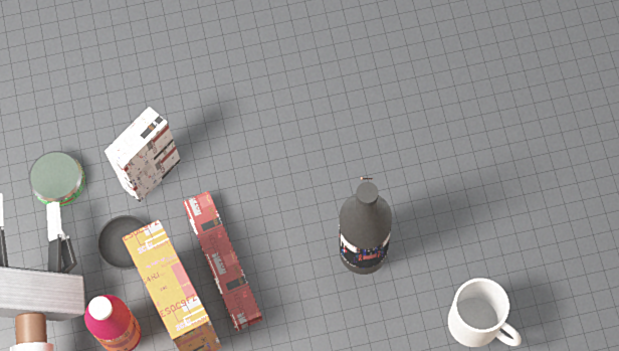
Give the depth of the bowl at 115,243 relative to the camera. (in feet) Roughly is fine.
Roughly 7 ft
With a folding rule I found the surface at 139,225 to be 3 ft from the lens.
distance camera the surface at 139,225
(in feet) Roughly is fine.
3 ft
